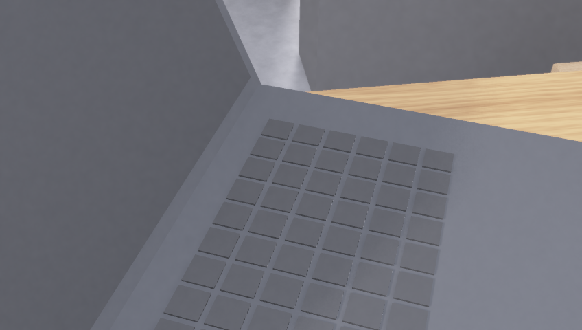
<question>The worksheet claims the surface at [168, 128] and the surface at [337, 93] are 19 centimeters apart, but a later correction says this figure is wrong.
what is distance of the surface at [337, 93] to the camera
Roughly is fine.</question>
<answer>43 centimeters.</answer>
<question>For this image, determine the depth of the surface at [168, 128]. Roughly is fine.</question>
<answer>33 centimeters.</answer>
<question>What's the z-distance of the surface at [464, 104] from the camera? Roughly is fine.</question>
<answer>43 centimeters.</answer>
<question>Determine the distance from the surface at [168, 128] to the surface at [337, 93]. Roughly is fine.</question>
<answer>15 centimeters.</answer>
